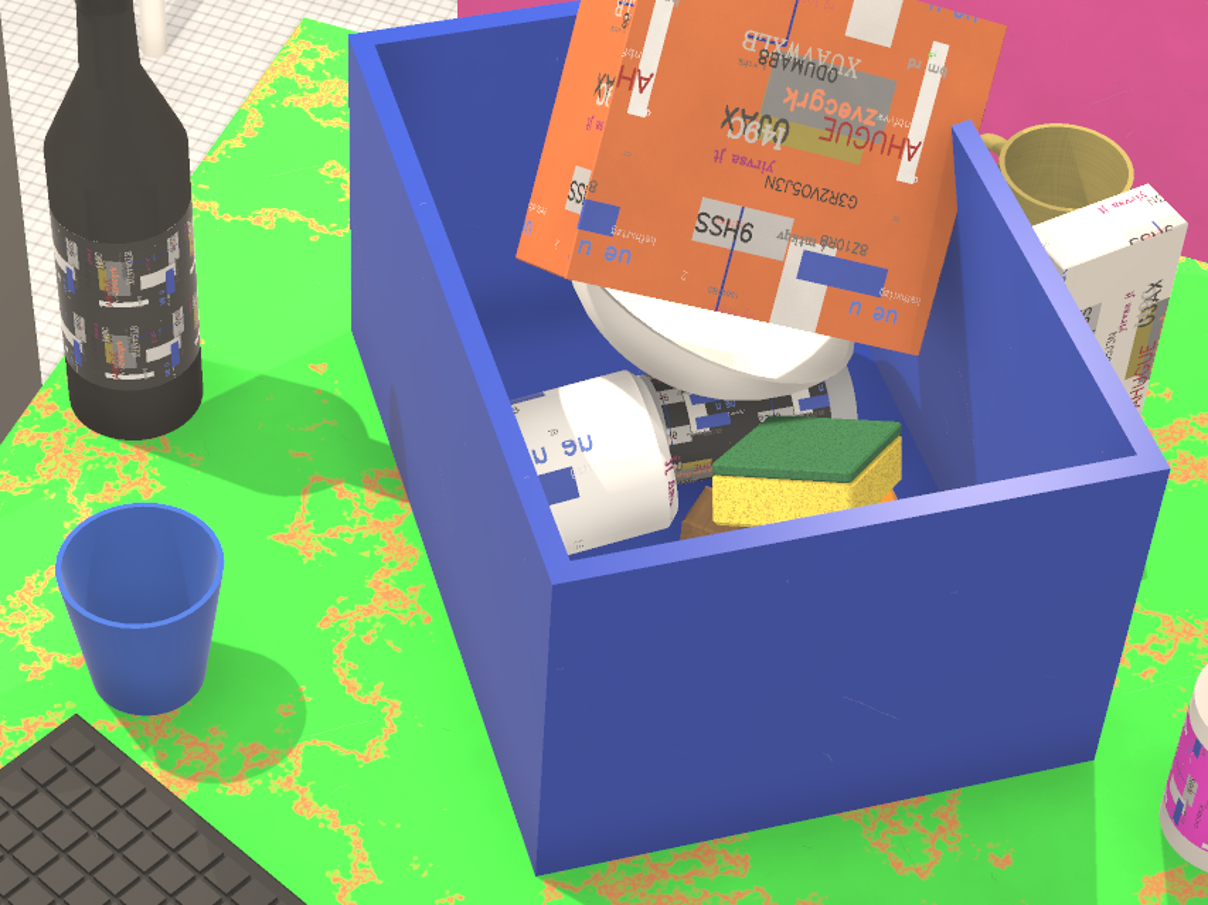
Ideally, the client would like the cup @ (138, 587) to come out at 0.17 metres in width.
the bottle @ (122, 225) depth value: 1.63 metres
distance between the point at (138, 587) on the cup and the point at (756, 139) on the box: 0.4 metres
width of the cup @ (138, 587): 0.07 metres
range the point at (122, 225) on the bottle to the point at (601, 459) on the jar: 0.28 metres
